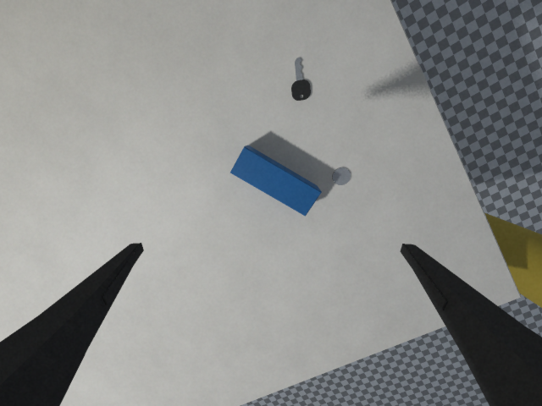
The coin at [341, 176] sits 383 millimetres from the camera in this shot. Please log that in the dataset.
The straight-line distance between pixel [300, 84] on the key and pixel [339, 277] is 304 millimetres.
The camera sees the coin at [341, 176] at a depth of 383 millimetres.
